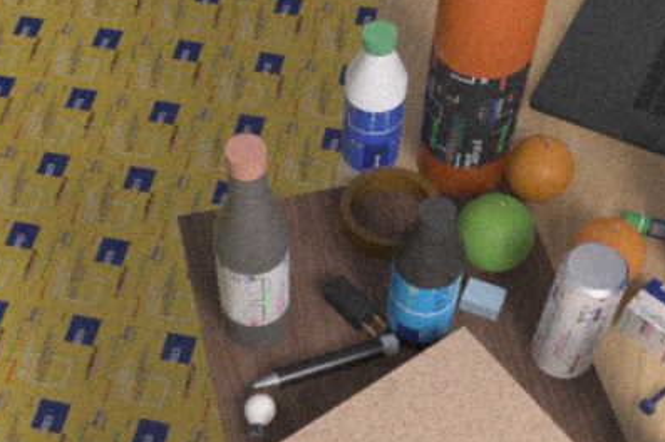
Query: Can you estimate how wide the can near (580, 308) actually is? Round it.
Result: 0.05 m
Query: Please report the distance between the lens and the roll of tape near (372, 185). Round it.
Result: 1.04 m
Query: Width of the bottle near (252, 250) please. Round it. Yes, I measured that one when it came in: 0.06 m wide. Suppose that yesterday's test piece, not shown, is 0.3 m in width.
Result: 0.06 m
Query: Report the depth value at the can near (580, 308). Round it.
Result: 0.9 m
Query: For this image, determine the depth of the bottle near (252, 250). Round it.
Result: 0.9 m
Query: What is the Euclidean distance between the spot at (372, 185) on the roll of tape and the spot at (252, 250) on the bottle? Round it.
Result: 0.26 m
